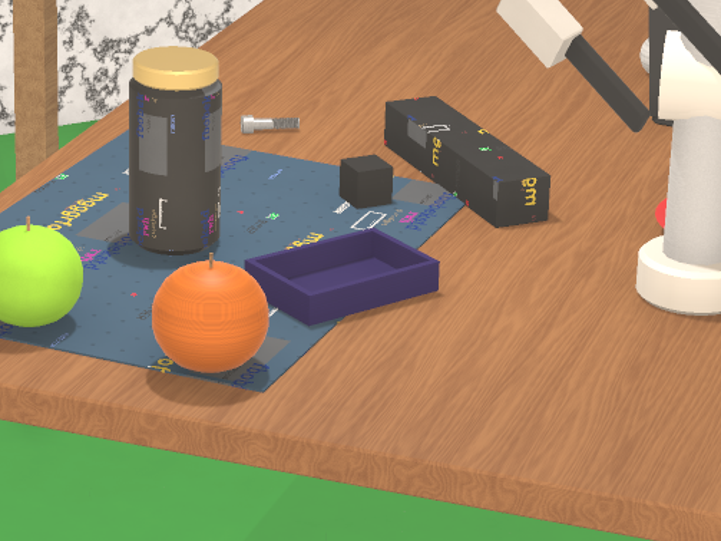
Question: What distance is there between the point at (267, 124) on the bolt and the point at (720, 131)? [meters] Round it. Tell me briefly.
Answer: Estimated: 0.5 metres.

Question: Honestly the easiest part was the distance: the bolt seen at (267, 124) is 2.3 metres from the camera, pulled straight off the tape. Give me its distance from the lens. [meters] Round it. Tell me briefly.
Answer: 2.3 metres.

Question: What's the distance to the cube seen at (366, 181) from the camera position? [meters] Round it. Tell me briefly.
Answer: The depth is 2.1 metres.

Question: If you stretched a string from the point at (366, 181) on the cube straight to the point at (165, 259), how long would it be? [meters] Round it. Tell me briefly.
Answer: 0.2 metres

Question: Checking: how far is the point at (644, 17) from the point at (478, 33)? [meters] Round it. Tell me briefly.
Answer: It comes to 0.2 metres.

